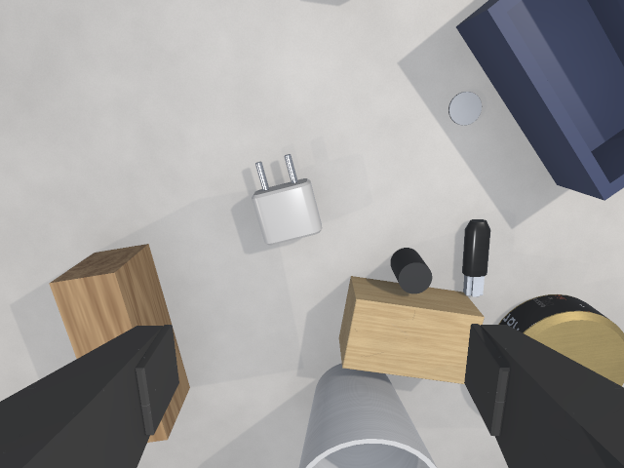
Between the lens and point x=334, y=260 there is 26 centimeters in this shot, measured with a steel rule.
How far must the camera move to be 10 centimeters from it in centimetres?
16 centimeters

